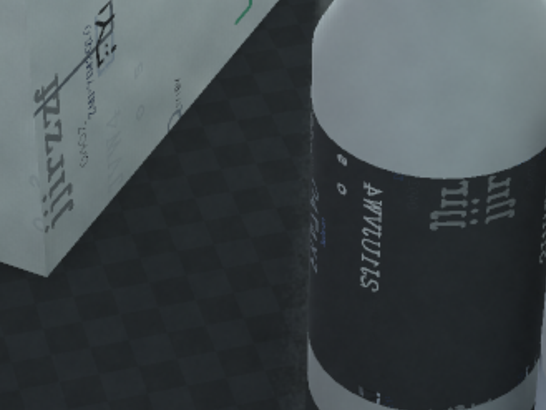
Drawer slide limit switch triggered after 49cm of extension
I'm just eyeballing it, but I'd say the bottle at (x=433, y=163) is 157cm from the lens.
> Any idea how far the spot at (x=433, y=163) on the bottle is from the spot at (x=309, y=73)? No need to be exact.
18cm.
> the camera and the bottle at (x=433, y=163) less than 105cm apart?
Yes.
